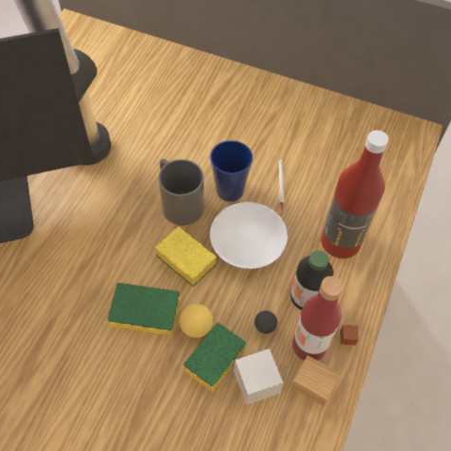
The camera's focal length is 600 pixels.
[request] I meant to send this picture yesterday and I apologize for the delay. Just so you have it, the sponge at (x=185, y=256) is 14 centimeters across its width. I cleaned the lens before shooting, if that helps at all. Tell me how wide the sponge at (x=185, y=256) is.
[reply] 14 centimeters.
